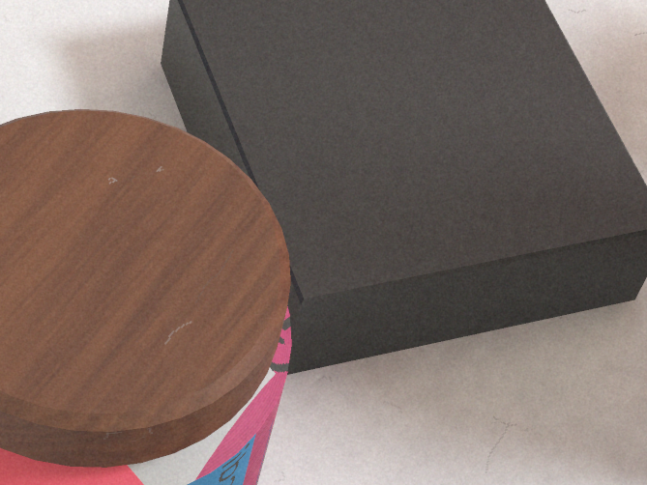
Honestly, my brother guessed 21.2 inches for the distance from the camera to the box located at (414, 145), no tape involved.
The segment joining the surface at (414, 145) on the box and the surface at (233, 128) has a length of 1.6 inches.
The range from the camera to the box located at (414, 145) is 16.7 inches.
